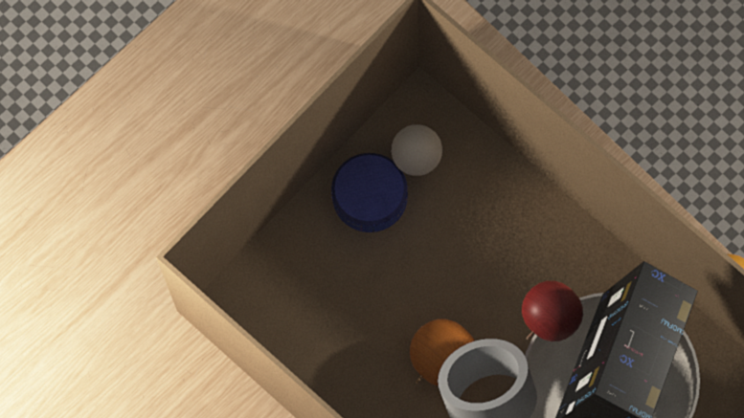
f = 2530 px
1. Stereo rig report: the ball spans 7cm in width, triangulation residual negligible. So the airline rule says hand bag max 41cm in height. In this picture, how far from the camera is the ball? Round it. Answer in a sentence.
The ball has a depth from the camera of 355cm.
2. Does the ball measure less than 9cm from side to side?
Yes
